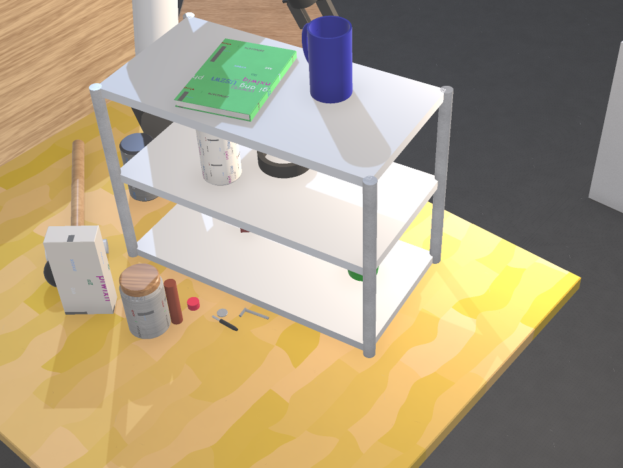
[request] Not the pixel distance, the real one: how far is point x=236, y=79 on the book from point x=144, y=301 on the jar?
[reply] approx 0.38 m
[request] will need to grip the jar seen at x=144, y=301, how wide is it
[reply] Just about 0.07 m.
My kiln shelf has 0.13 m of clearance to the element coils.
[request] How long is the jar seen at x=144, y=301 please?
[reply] Approximately 0.13 m.
